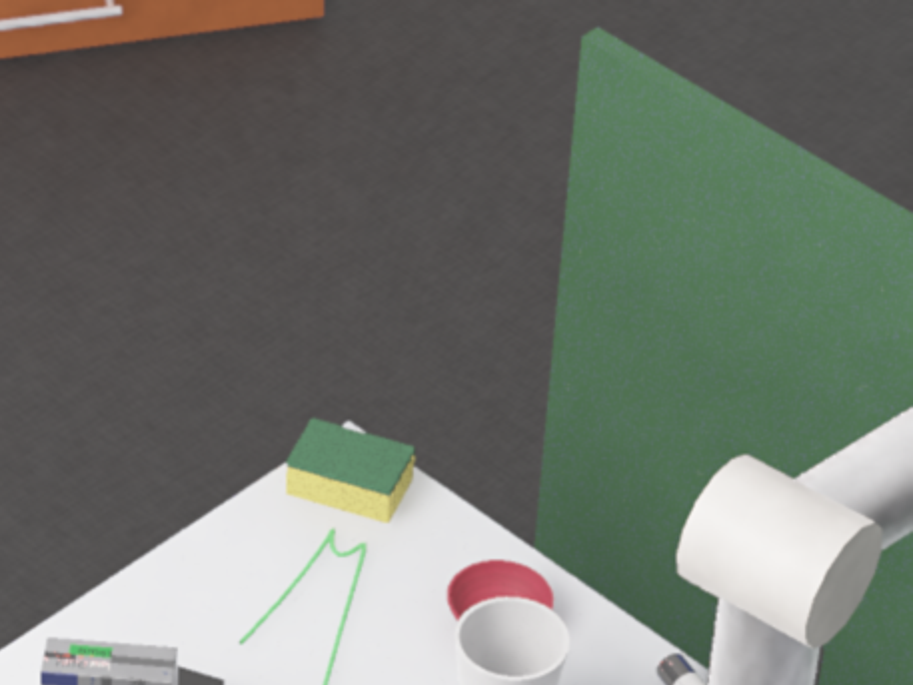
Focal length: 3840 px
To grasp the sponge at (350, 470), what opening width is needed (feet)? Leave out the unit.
0.2

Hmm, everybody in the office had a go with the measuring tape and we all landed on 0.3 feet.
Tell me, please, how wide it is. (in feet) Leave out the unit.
0.3

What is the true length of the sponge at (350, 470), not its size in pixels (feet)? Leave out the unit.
0.4

